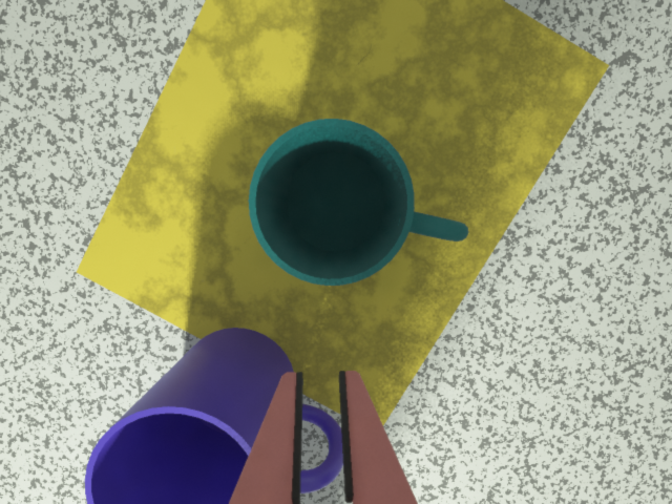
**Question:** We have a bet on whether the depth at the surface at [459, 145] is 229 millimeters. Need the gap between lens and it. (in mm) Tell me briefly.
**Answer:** 256 millimeters from the camera.

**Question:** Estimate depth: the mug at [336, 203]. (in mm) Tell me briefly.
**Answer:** 258 millimeters or so.

